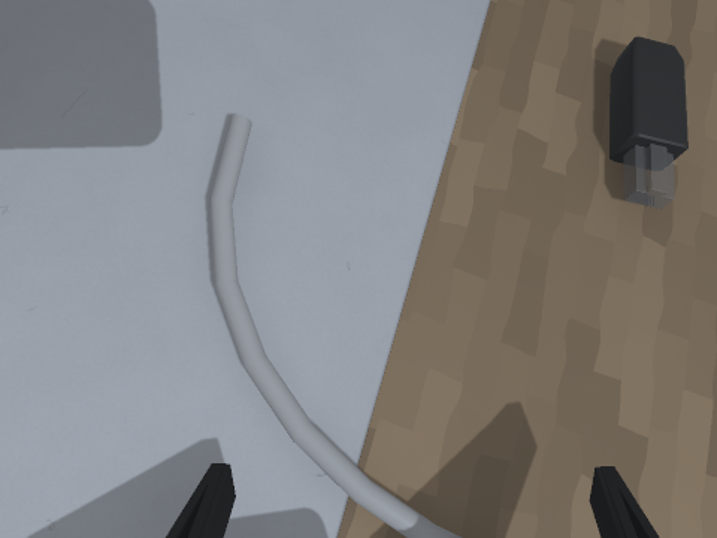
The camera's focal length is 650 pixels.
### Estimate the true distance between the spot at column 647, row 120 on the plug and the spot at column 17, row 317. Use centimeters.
I get 16.9 cm.

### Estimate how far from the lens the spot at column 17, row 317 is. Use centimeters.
Maybe 15 cm.

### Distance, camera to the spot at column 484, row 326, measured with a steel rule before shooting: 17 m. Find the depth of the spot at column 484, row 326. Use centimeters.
That 17 m doesn't fit this picture. I'd estimate 16.6 cm.

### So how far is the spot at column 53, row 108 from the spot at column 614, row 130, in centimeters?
Roughly 15.5 cm.

